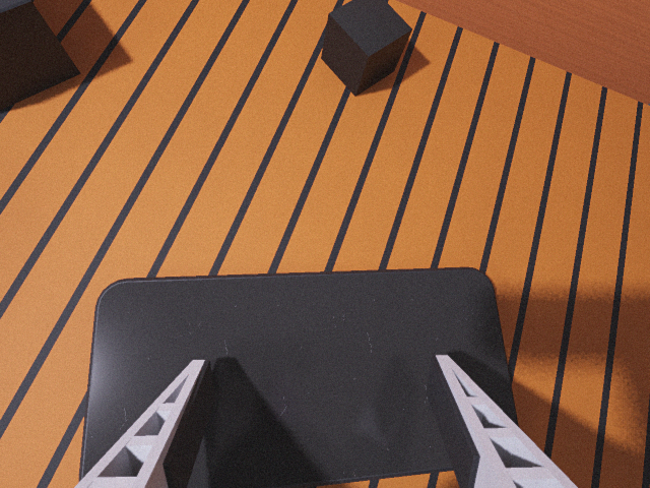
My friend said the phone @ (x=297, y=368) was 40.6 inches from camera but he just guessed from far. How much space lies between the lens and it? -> About 5.6 inches
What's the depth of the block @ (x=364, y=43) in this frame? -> About 6.5 inches
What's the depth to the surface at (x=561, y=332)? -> About 6.7 inches
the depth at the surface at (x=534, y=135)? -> About 7.8 inches
